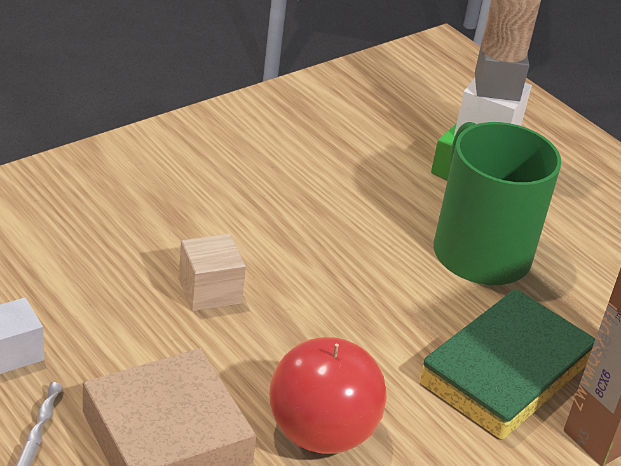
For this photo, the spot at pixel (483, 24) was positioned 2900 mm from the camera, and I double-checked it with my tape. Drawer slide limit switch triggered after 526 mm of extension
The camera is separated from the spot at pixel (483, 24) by 2900 mm.
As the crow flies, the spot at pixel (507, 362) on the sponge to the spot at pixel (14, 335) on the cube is 423 mm.
